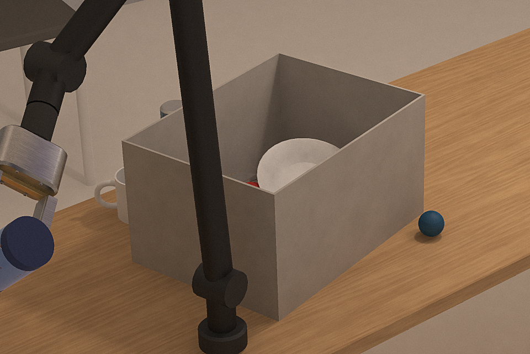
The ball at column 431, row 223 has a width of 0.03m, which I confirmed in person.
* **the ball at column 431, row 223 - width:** 0.03m
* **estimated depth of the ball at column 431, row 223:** 1.87m
